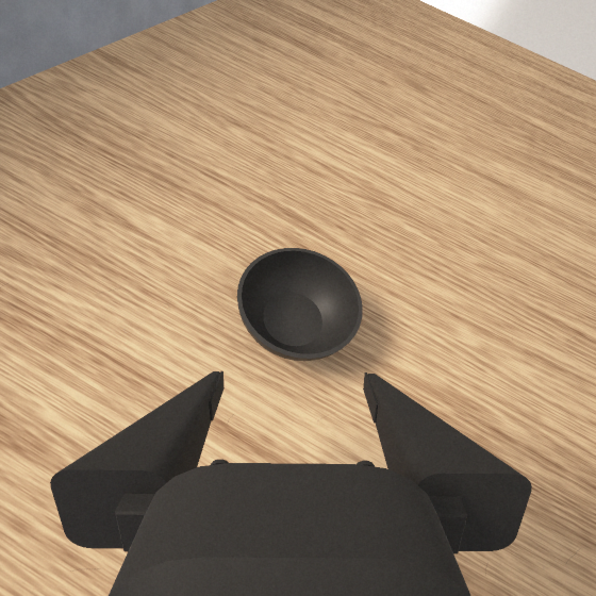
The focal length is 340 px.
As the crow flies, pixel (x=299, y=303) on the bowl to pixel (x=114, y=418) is 14.7 cm.
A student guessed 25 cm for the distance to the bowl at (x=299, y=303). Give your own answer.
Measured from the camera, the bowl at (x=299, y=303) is 27.1 cm away.
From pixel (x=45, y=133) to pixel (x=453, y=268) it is 40.8 cm.
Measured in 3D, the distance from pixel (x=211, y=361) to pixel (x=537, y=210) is 43.2 cm.
